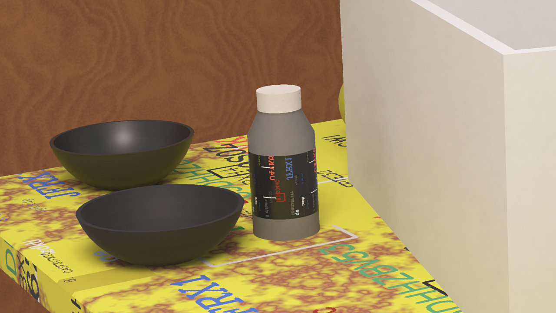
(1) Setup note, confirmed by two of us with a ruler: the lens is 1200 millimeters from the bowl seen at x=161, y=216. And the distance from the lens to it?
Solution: 1200 millimeters
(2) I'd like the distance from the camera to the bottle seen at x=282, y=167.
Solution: 1163 millimeters
